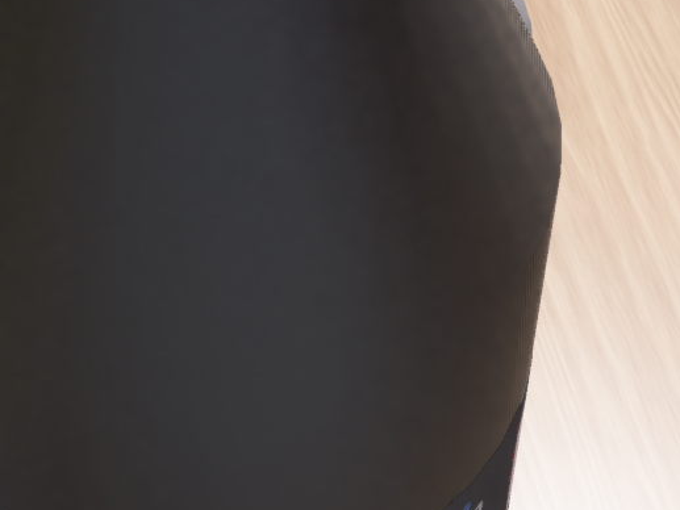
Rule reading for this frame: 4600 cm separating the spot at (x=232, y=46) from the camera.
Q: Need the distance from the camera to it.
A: That 4600 cm doesn't fit this picture. I'd estimate 18.1 cm.
